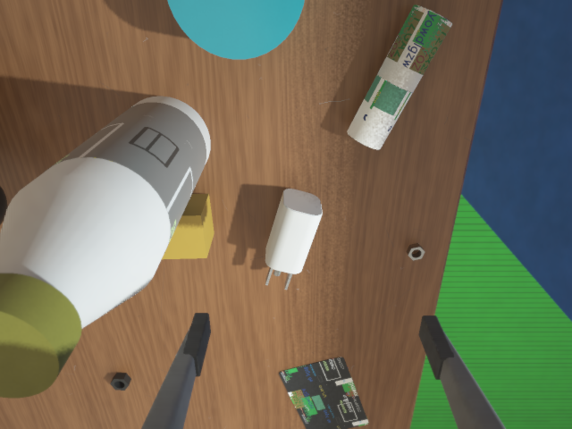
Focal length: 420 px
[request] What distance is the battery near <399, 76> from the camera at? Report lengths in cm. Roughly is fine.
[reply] I'd estimate 21 centimetres.
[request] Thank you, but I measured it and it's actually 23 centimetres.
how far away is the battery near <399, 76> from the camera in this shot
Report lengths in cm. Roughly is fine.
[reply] 23 centimetres.
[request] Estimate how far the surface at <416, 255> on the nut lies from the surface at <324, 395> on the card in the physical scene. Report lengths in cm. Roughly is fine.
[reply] 17 centimetres
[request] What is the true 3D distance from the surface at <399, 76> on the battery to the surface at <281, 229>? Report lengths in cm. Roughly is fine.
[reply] It comes to 11 centimetres.
